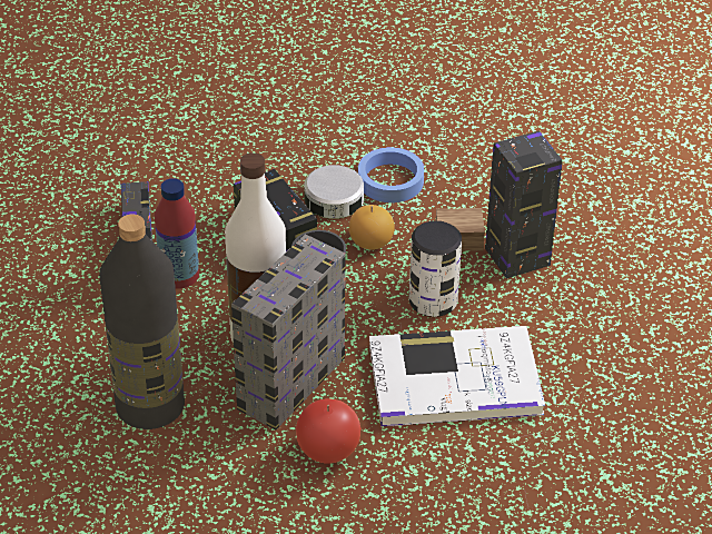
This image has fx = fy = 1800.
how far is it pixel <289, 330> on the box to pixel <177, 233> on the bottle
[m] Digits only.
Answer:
0.28
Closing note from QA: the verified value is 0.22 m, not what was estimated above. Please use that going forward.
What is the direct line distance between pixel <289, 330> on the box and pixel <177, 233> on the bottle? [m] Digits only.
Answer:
0.22
